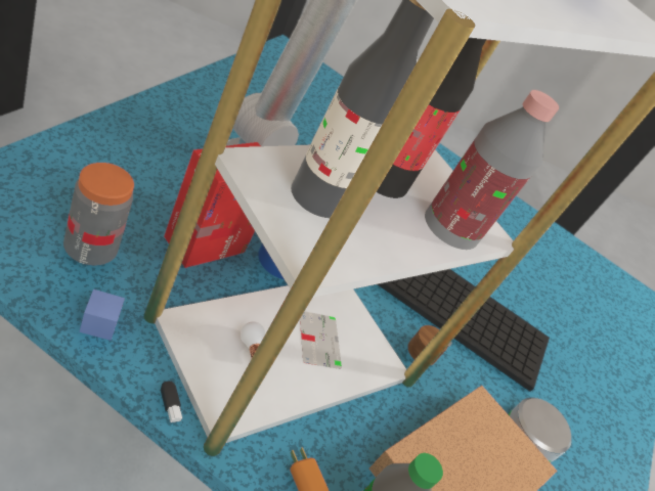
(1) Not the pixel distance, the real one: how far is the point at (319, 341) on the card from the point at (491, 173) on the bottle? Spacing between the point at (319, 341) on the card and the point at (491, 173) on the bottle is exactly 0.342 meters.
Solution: From the point at (319, 341) on the card to the point at (491, 173) on the bottle it is 0.342 meters.
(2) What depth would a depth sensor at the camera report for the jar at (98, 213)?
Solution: The camera is separated from the jar at (98, 213) by 0.737 meters.
